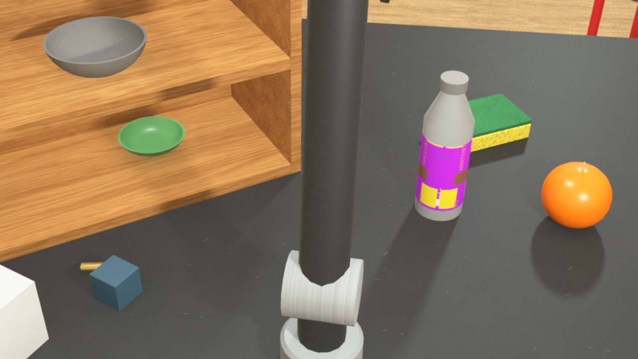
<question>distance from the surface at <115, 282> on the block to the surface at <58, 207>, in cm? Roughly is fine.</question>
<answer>18</answer>
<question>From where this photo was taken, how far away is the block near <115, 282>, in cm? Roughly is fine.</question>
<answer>85</answer>
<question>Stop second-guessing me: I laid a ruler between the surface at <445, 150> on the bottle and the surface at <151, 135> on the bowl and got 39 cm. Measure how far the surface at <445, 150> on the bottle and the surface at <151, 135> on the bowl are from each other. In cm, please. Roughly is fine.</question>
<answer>39</answer>
